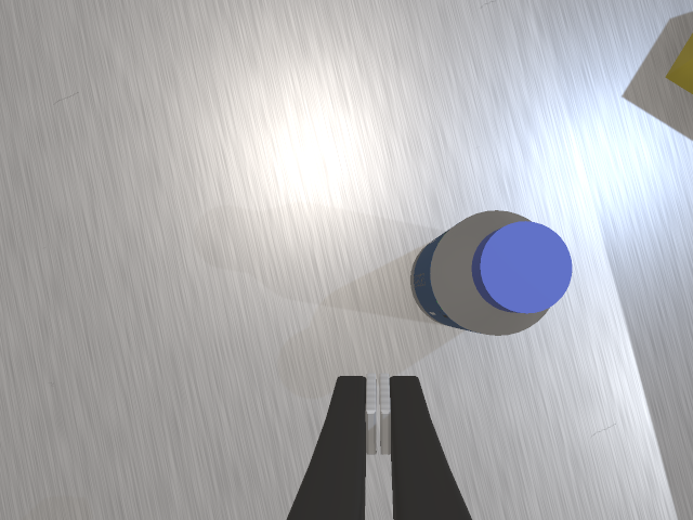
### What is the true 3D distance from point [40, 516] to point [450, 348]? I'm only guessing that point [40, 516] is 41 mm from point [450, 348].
Approx. 225 mm

